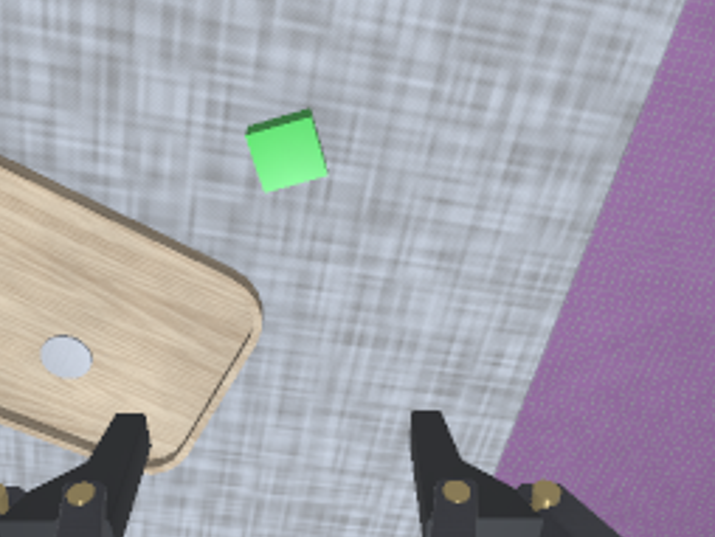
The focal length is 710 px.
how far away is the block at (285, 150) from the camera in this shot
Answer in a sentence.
The block at (285, 150) is at a depth of 291 mm.
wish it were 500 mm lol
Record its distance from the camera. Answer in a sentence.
Seen from the camera, the block at (285, 150) lies at a depth of 291 mm.
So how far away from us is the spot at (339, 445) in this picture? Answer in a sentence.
The spot at (339, 445) has a depth from the camera of 380 mm.
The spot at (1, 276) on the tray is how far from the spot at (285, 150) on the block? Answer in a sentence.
The direct distance between the spot at (285, 150) on the block and the spot at (1, 276) on the tray works out to 147 mm.
